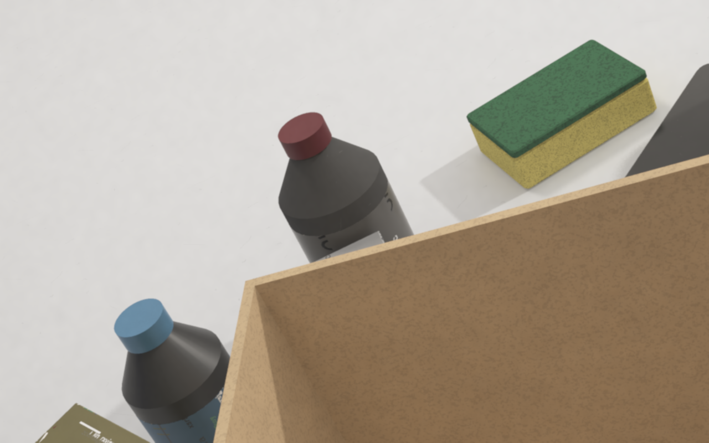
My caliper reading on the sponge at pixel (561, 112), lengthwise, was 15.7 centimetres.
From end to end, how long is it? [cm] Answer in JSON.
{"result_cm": 15.7}
